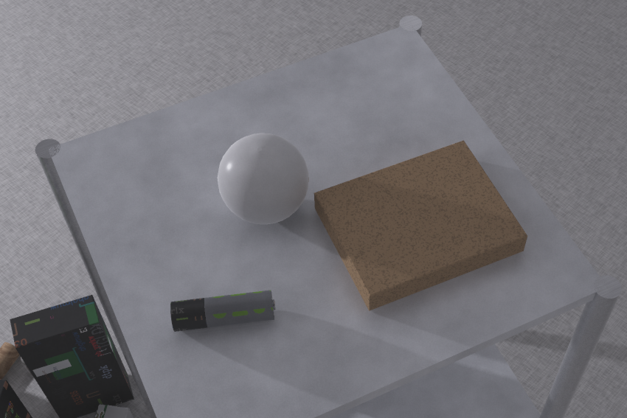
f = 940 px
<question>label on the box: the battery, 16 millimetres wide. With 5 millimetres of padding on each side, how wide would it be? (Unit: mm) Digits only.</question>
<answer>26</answer>
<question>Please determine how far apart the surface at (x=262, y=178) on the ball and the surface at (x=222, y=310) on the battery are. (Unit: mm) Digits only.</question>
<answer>76</answer>
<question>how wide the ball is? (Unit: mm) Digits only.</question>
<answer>51</answer>
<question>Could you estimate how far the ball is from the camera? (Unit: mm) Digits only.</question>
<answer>520</answer>
